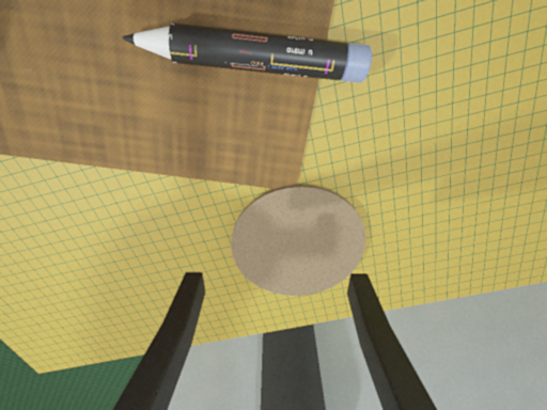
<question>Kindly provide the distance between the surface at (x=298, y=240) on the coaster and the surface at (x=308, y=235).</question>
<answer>approximately 0.008 meters</answer>
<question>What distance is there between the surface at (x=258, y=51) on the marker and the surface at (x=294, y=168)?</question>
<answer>approximately 0.073 meters</answer>
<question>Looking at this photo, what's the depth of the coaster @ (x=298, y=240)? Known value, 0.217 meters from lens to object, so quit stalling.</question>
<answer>0.217 meters</answer>
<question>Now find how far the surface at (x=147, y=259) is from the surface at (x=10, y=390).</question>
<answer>approximately 1.905 meters</answer>
